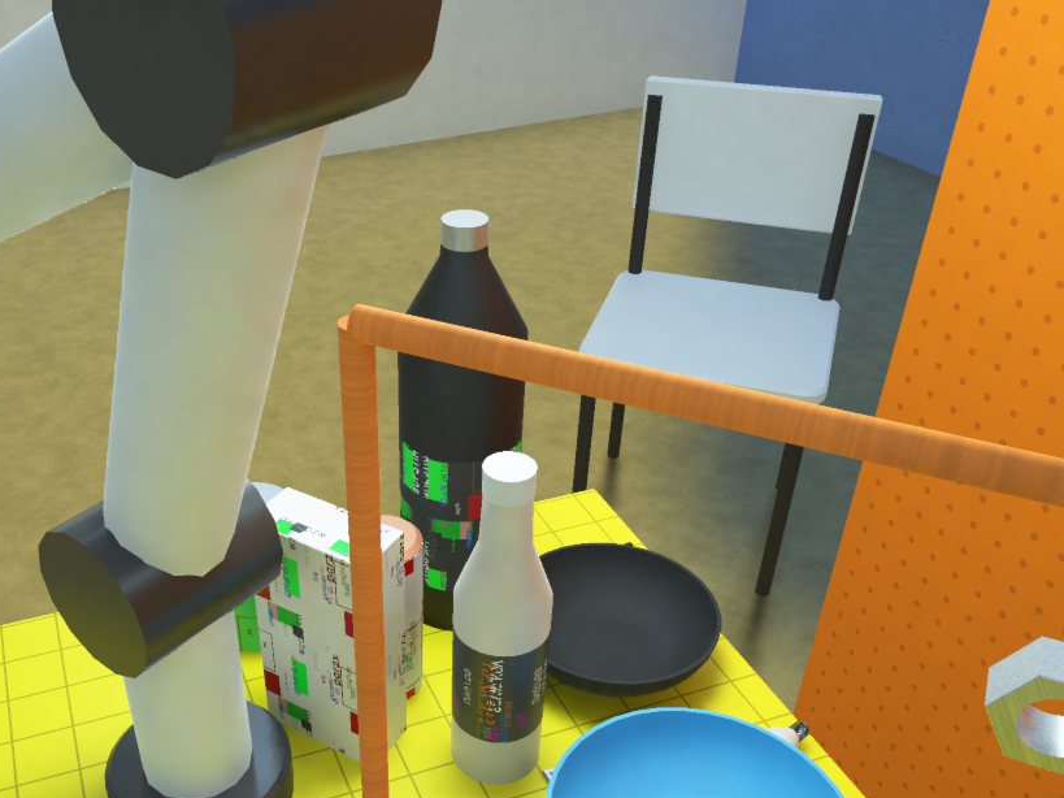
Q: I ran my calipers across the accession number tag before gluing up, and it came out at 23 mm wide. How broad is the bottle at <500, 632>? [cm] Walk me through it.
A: Distance from the camera ≈ 65.8 cm
Edges: (454, 616), (550, 620)
Apparent size = √((550 - 454)² + (620 - 616)²) = 96 px
Focal length ≈ 1110 px
Physical size = distance from the camera × apparent size / focal length = 65.8 × 96 / 1110 = 5.7 cm
